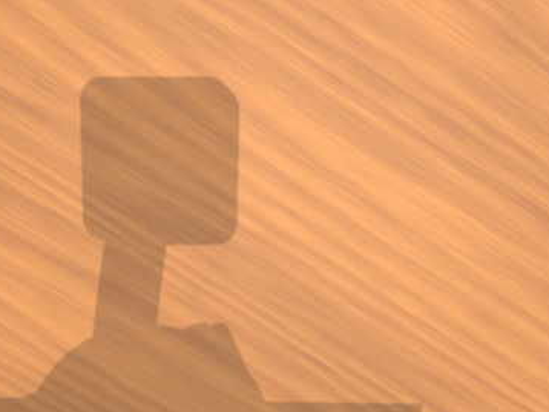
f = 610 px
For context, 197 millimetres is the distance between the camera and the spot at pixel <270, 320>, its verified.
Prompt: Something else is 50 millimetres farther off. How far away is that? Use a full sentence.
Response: That would be 247 millimetres.

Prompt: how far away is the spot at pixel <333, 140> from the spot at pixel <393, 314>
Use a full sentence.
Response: From the spot at pixel <393, 314> to the spot at pixel <333, 140> it is 60 millimetres.

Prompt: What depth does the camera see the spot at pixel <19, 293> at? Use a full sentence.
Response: The distance between the lens and the spot at pixel <19, 293> is 192 millimetres.

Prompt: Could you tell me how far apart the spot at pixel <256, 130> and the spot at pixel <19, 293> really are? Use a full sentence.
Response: Measured in 3D, the distance from the spot at pixel <256, 130> to the spot at pixel <19, 293> is 92 millimetres.

